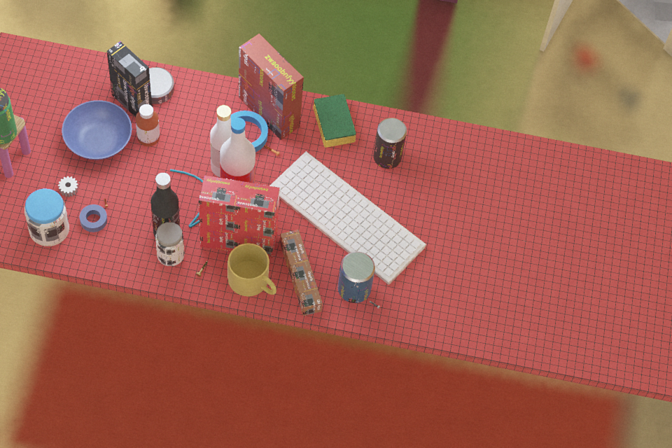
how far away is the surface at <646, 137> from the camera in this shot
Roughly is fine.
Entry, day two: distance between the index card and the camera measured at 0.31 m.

4.4 m

